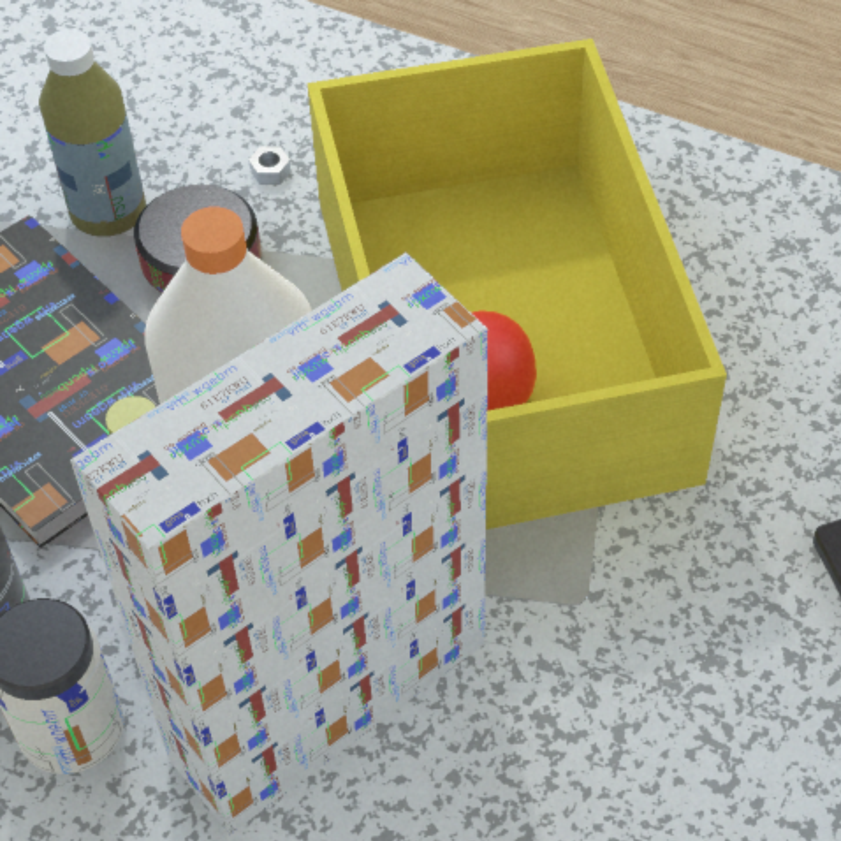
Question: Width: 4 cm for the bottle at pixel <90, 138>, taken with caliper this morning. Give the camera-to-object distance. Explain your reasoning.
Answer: Real span = 4.0 cm, as given
Endpoints: (50, 142), (127, 123)
Apparent span = √((127 - 50)² + (142 - 123)²) = 79 px
Focal length ≈ 1780 px
Distance = focal length × real span / apparent span = 1780 × 4.0 / 79 = 90.1 cm
